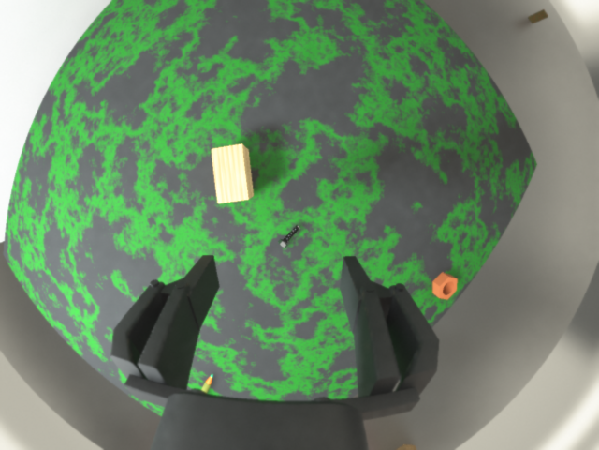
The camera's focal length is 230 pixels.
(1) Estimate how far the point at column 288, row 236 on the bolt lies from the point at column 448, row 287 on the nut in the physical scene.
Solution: 23.8 centimeters.
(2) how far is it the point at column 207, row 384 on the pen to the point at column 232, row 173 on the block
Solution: 30.5 centimeters.
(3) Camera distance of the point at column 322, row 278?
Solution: 26.3 centimeters.
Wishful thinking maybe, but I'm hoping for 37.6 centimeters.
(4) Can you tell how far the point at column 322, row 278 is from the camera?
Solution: 26.3 centimeters.
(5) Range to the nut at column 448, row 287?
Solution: 27.7 centimeters.
